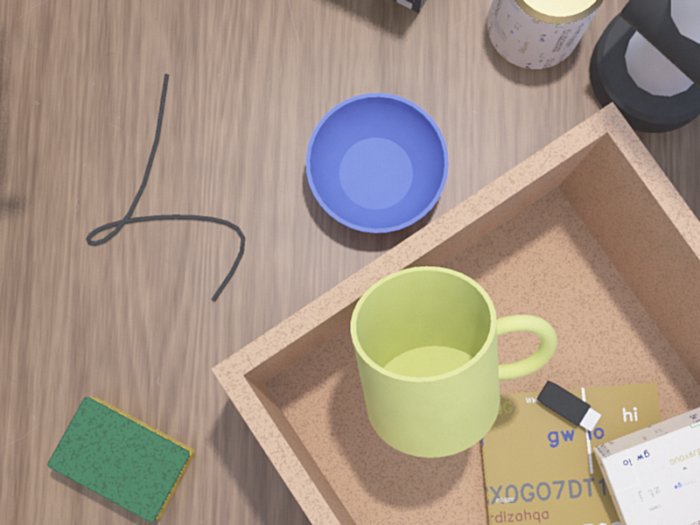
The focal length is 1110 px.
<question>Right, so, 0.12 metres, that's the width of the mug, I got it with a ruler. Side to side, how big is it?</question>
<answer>0.12 metres.</answer>
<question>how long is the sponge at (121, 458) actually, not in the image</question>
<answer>0.1 metres.</answer>
